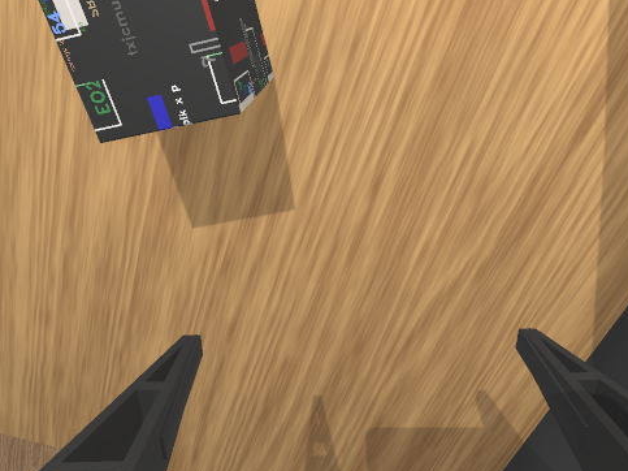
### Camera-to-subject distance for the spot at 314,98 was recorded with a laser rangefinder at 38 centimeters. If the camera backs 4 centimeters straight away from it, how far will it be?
42 centimeters

